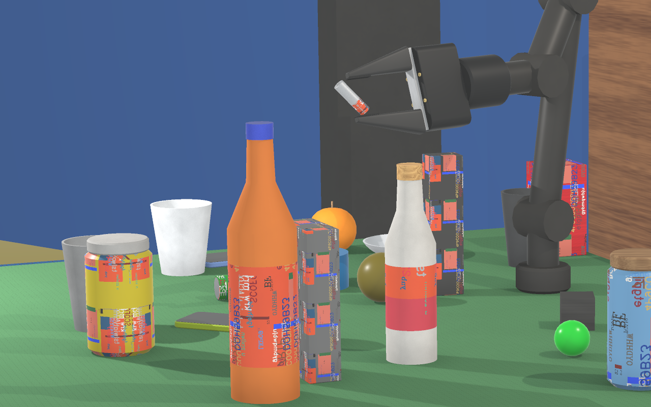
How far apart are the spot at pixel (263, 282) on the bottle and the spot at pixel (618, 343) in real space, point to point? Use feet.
1.3
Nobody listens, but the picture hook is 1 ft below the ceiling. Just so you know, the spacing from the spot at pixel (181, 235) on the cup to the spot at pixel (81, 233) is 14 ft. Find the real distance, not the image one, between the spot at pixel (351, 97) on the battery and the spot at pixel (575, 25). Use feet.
1.2
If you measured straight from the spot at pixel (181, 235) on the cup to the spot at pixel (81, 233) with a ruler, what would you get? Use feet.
14
